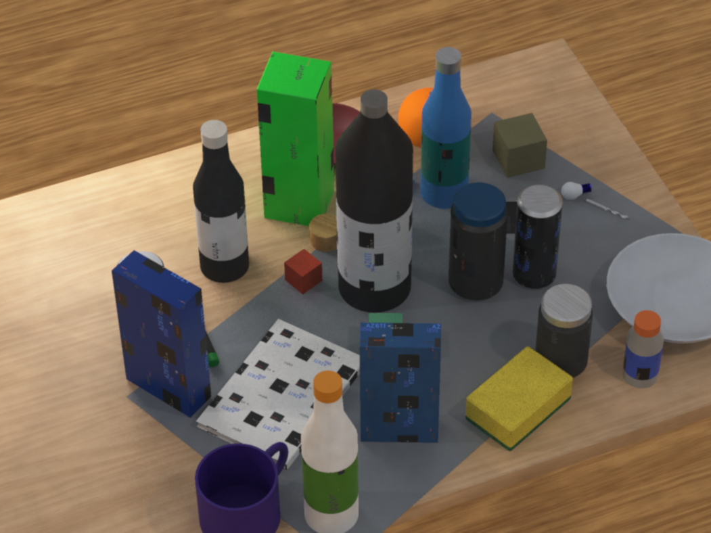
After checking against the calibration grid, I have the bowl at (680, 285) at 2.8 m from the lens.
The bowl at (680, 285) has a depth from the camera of 2.8 m.
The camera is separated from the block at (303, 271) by 2.8 m.
